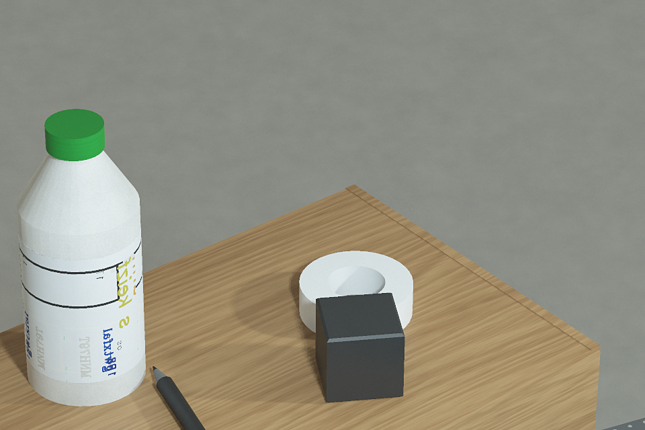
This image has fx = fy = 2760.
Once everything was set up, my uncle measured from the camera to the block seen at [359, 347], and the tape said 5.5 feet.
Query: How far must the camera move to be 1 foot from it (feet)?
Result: 4.5 feet.
